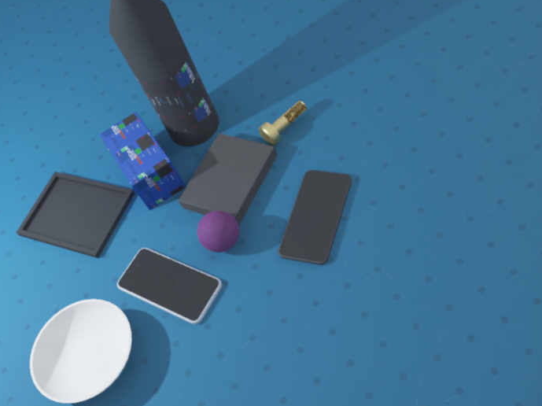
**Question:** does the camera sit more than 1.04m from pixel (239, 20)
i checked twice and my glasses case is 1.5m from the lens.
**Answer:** Yep

